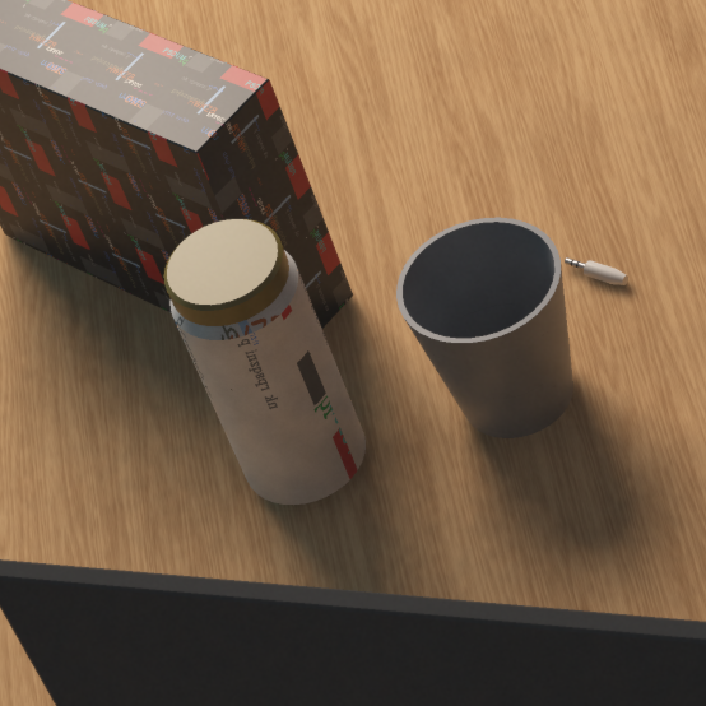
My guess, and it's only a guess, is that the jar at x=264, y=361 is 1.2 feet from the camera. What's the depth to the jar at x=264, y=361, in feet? 4.7 feet
